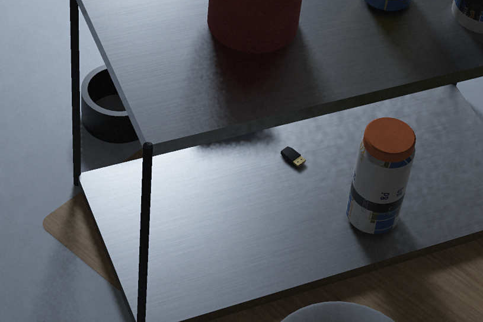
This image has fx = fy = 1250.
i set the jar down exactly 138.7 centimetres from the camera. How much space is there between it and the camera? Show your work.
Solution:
Distance ≈ 138.7 cm (given)
No estimate is needed, so the answer is 138.7 cm.
